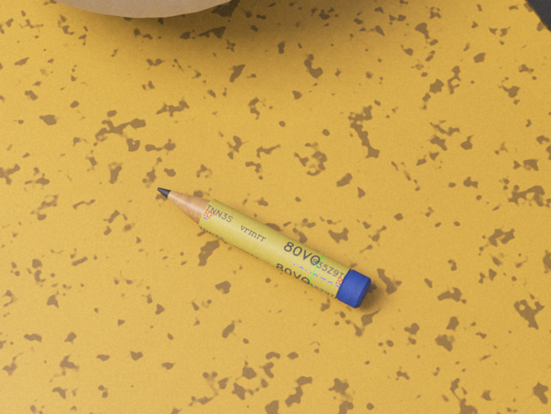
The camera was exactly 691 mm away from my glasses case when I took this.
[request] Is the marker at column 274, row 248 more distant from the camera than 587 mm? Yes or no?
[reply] no
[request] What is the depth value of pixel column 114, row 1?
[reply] 494 mm
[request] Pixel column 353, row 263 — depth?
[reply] 514 mm
